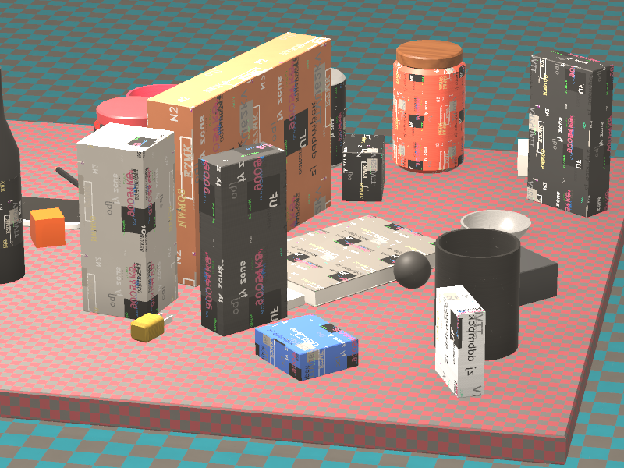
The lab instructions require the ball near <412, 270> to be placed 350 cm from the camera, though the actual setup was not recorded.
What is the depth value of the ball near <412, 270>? Roughly 271 cm.
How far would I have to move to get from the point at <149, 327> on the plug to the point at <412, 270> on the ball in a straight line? Roughly 30 cm.
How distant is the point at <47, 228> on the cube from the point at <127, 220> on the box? Roughly 25 cm.
